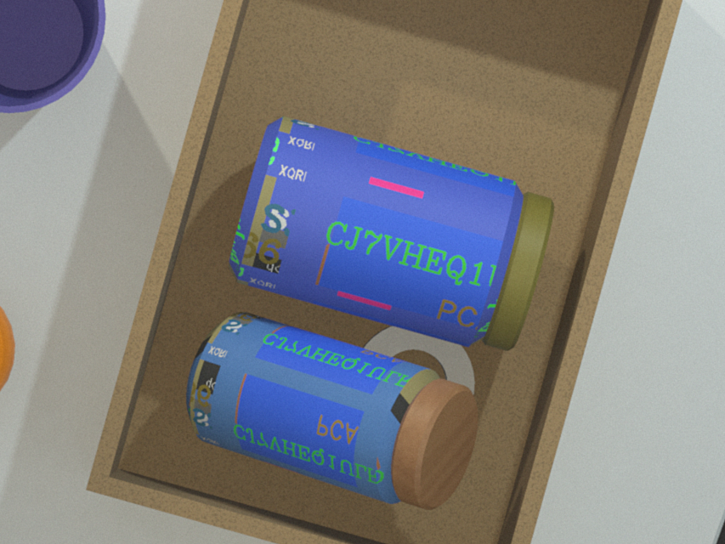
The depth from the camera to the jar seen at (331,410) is 1.4 m.
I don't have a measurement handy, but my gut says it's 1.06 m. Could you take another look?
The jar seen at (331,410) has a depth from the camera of 1.4 m.
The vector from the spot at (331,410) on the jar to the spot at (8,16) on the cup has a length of 0.25 m.
